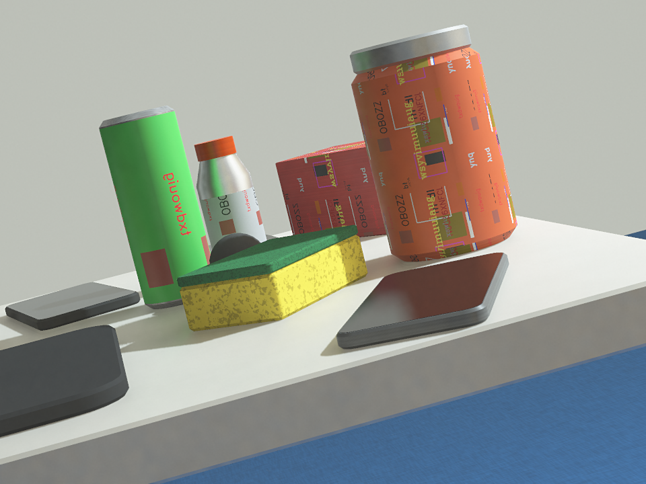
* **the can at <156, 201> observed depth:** 893 millimeters
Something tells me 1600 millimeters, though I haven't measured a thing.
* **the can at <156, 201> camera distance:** 893 millimeters
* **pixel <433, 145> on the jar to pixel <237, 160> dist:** 224 millimeters
